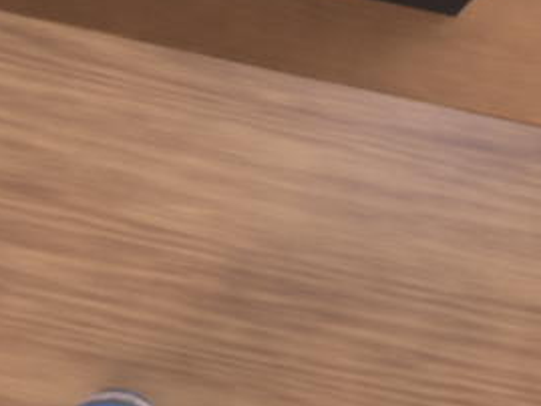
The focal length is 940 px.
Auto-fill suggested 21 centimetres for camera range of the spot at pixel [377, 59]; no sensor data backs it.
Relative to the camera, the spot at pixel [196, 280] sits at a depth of 44.8 centimetres.
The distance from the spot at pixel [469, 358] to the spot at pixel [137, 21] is 79.2 centimetres.
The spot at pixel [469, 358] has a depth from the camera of 46 centimetres.
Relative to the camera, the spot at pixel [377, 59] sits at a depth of 118.1 centimetres.
